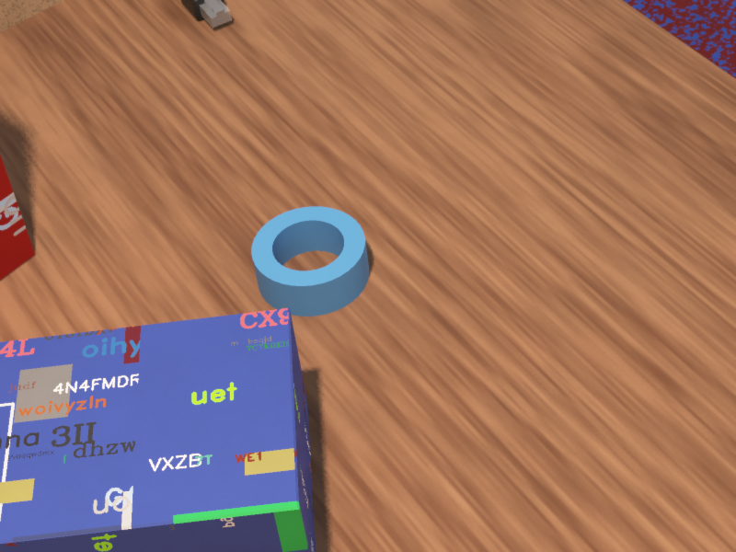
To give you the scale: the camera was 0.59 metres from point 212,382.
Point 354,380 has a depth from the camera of 0.664 metres.
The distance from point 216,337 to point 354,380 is 0.082 metres.
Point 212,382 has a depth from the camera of 0.59 metres.
